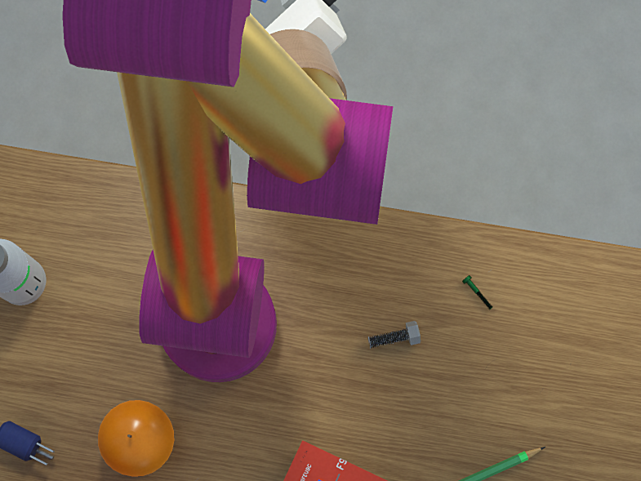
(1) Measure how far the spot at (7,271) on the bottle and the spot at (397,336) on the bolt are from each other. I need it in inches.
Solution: approx 14.1 in
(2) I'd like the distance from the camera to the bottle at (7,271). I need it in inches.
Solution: It's 44.8 in away.
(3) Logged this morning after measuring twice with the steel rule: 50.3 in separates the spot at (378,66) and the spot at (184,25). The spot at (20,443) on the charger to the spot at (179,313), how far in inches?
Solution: 9.3 in
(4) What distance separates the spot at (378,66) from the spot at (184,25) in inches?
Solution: I get 50.3 in.
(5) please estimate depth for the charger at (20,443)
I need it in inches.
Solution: The depth is 44.7 in.
